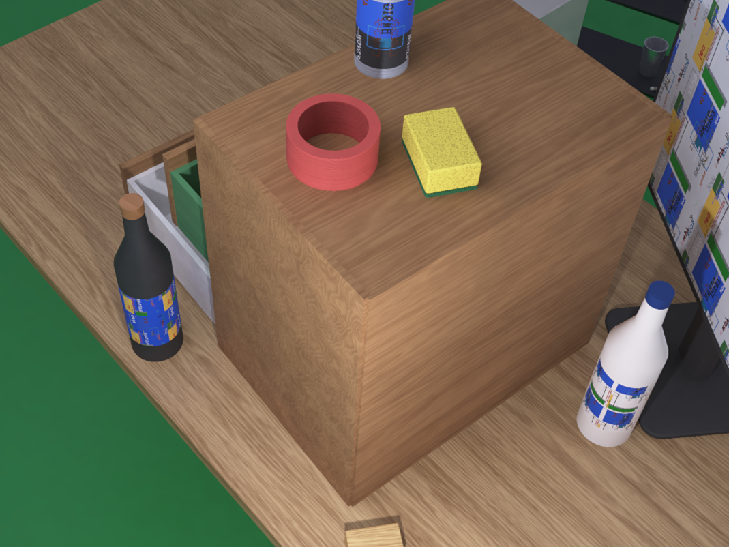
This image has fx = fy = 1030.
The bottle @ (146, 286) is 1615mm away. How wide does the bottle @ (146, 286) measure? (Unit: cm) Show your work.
Distance from the camera = 161.5 cm (given)
Opposite edges: (117, 282), (173, 272)
Apparent size = sqrt((173 - 117)^2 + (282 - 272)^2) = 57 px
True size = distance from the camera * apparent size / focal length = 161.5 * 57 / 1030 = 8.9 cm
